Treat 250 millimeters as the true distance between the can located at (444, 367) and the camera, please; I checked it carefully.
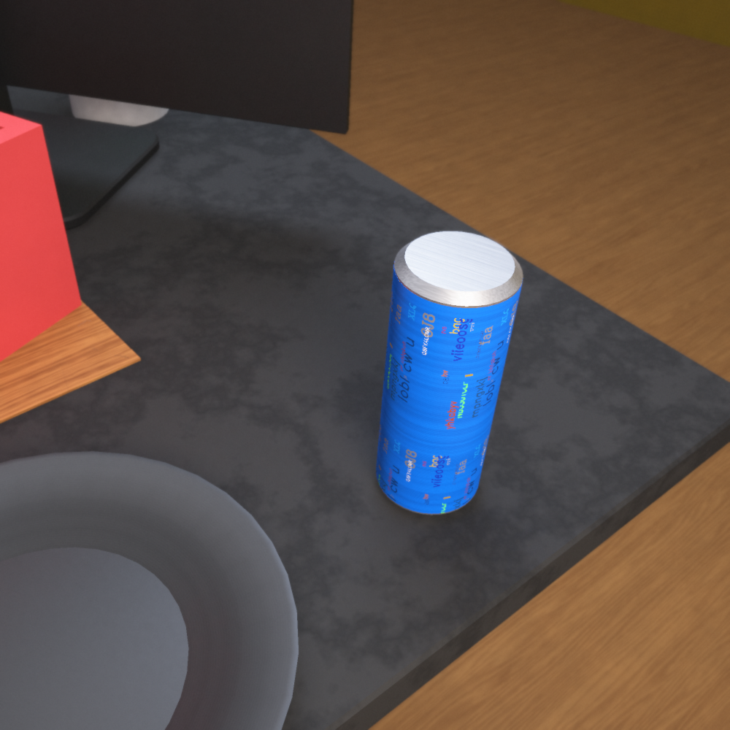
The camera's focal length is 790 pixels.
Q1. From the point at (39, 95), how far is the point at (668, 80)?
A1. ~2055 millimeters

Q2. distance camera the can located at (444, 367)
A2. 250 millimeters

